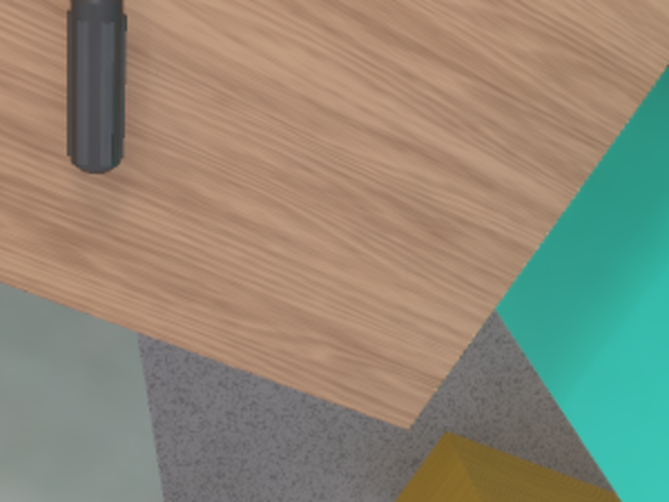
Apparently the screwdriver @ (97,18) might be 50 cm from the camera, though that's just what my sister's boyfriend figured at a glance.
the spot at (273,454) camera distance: 160 cm.
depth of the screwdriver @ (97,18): 42 cm.
